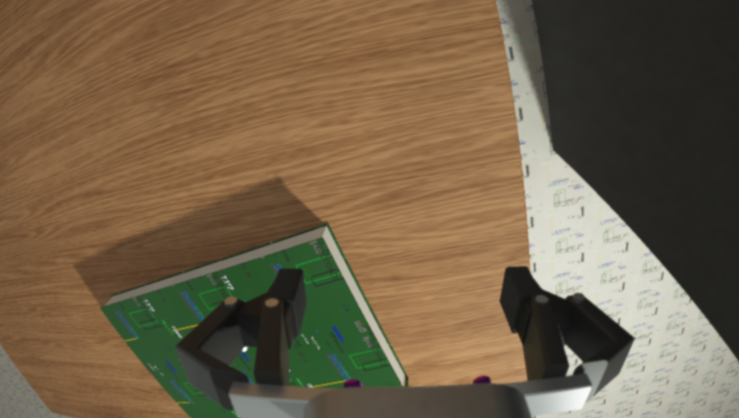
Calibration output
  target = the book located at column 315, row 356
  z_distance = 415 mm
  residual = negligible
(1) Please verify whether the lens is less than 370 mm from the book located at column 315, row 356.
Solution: No.
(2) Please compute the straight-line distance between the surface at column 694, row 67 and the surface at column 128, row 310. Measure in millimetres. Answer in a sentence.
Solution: It comes to 829 mm.
